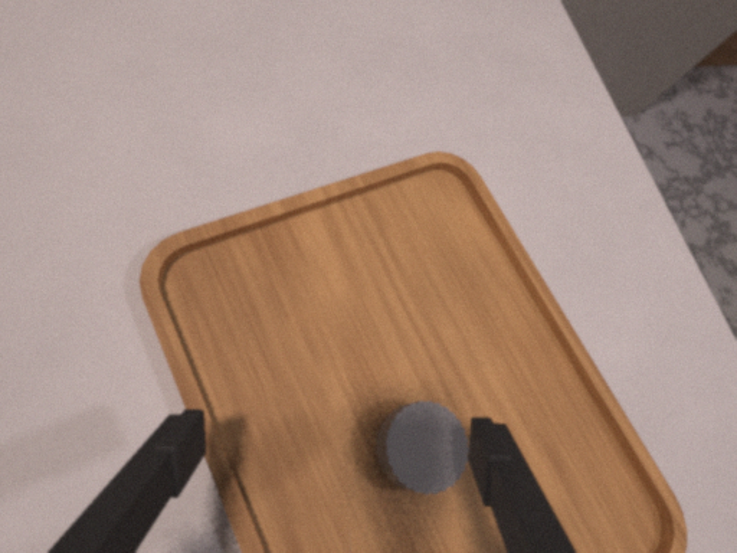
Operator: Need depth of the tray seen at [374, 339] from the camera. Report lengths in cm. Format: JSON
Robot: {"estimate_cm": 21.1}
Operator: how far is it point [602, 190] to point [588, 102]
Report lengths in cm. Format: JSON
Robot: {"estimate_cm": 7}
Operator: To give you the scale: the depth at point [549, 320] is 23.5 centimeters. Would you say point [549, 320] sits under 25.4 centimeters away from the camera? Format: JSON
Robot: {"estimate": true}
